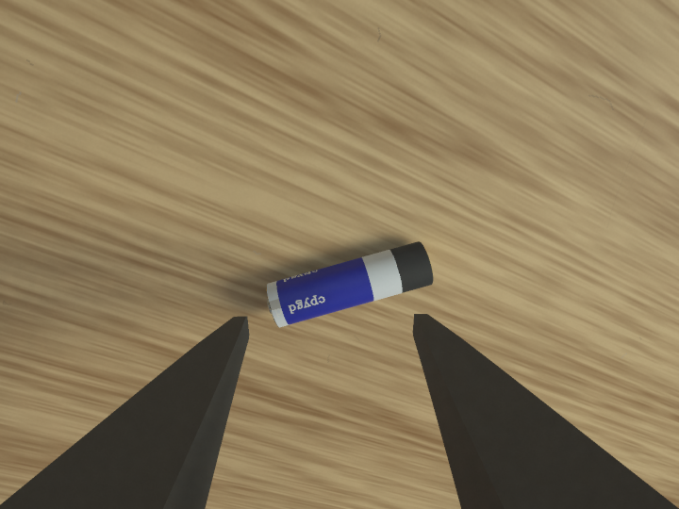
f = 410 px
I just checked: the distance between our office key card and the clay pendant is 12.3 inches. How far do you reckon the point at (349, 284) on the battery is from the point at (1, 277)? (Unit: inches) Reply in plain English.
A straight line from the point at (349, 284) on the battery to the point at (1, 277) would be 4.1 inches long.
